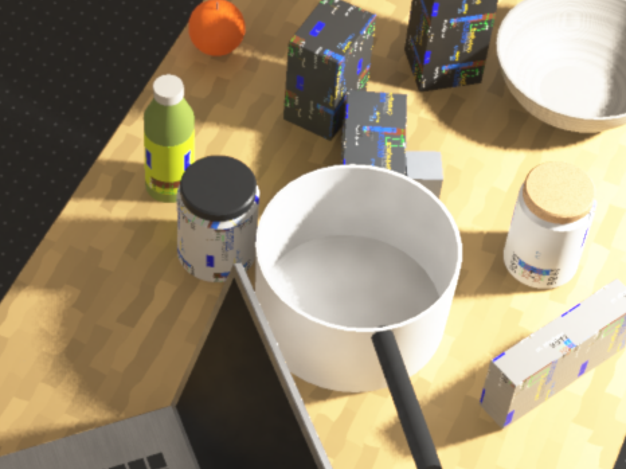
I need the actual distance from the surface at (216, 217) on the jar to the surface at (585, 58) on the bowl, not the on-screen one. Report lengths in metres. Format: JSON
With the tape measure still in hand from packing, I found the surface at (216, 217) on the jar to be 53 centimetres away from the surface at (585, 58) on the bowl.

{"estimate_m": 0.53}

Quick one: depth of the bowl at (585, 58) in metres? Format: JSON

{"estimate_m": 2}

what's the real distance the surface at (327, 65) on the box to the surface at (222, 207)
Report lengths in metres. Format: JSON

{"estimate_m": 0.22}

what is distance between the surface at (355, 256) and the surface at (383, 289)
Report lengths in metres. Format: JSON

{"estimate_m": 0.05}

